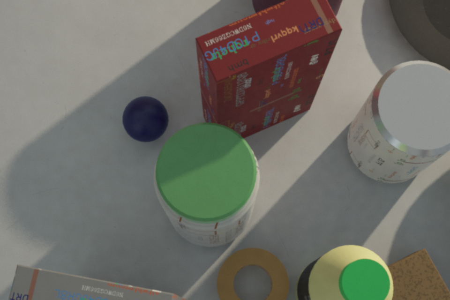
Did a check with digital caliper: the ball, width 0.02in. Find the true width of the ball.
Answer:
That 0.02in doesn't fit this picture. I'd estimate 1.5in.
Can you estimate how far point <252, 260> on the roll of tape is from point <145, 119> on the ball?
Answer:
5.8in
